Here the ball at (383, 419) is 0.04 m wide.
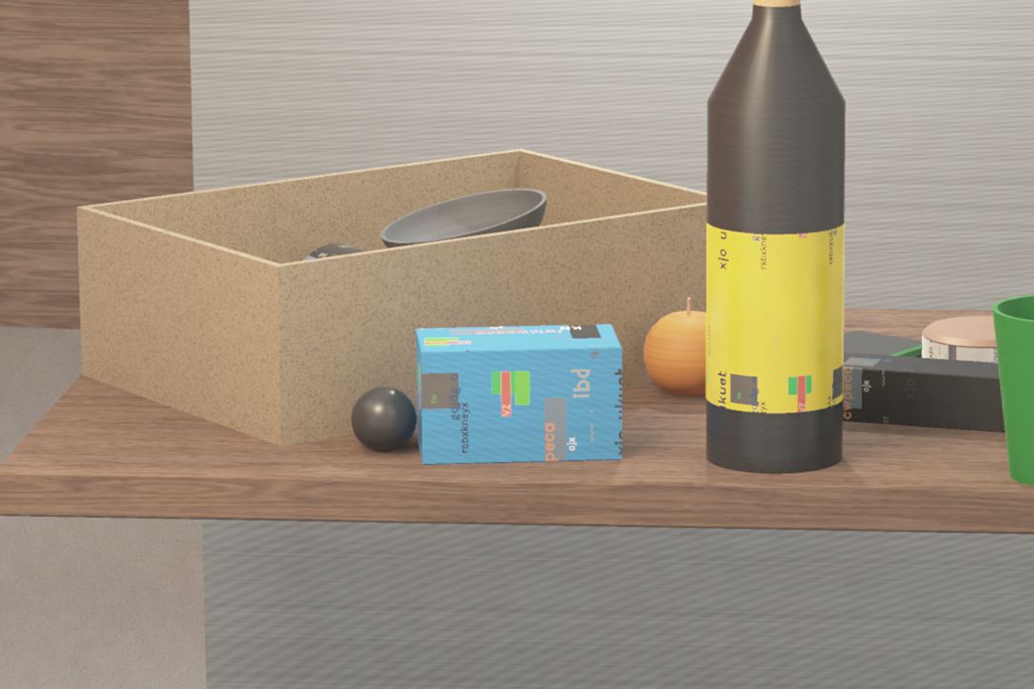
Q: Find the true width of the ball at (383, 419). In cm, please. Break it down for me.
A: True span = 4.0 cm (given)
So the width is 4.0 cm.
